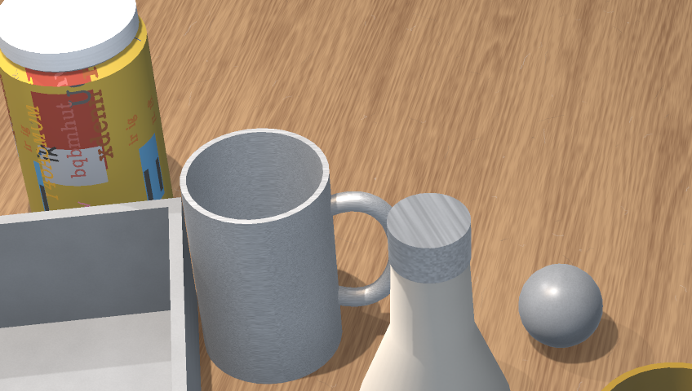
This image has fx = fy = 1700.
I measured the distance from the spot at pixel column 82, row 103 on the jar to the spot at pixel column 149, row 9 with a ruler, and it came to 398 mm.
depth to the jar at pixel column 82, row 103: 1169 mm
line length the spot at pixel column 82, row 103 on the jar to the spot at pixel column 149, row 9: 398 mm
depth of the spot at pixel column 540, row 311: 1162 mm
